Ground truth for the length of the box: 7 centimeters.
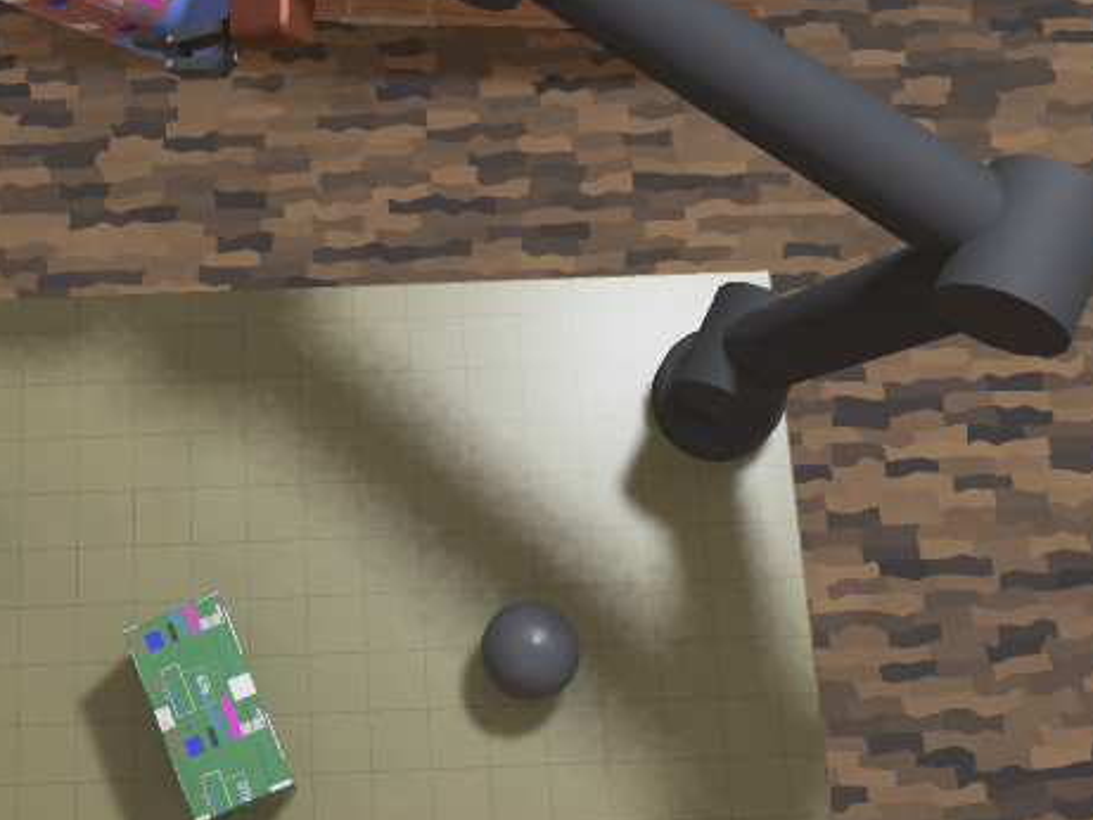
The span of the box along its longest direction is 7 centimeters.
